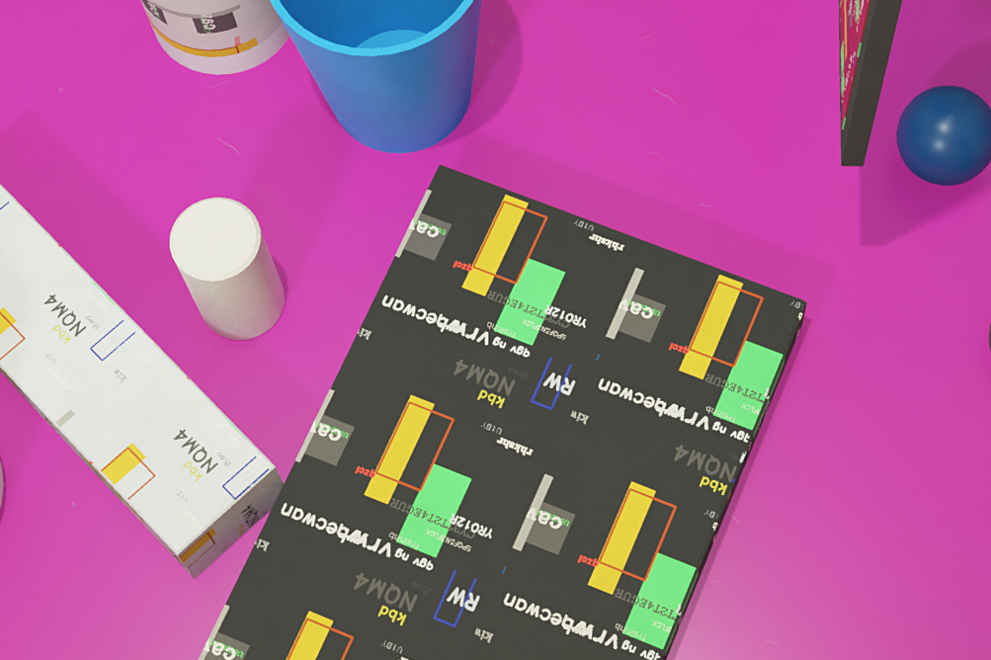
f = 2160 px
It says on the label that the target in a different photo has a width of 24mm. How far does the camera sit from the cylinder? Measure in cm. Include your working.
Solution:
Physical size ≈ 3.3 cm
Edge pixels: (187, 287), (268, 249)
Size in the image = √((268 − 187)² + (287 − 249)²) = 89 px
Distance from the camera = focal length × physical size ÷ size in the image = 2160 × 3.3 ÷ 89 = 80.1 cm
